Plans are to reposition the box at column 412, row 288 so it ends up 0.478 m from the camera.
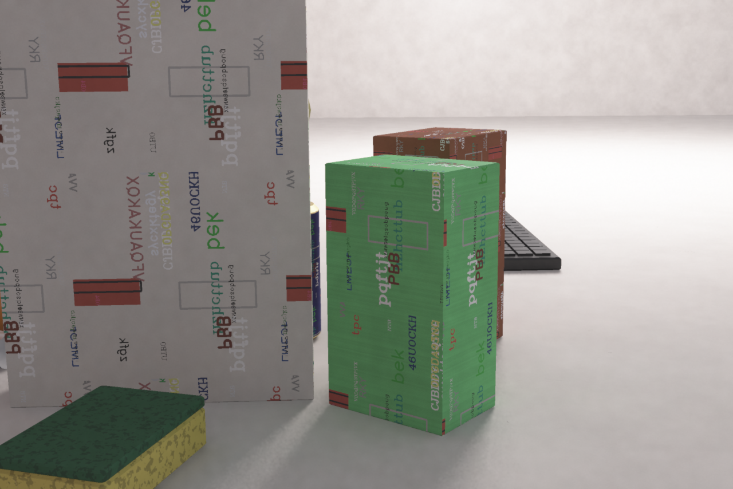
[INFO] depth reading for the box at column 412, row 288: 0.571 m
